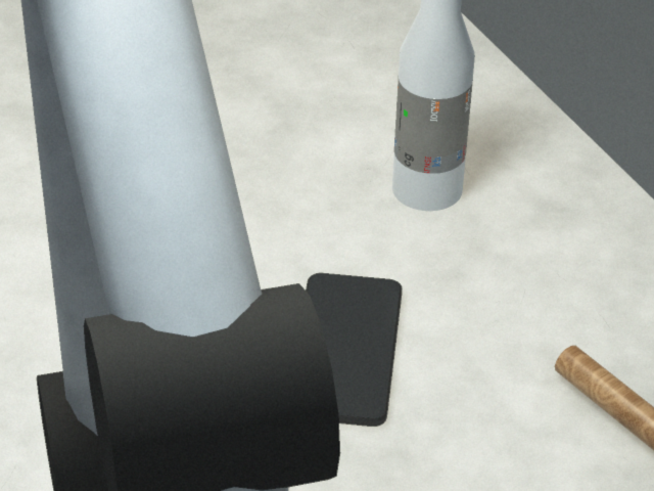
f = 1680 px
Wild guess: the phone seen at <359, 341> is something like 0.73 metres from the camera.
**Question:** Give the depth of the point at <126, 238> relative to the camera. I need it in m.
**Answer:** 0.714 metres or so.

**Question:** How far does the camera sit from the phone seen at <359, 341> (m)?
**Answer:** Somewhere near 1.277 metres.

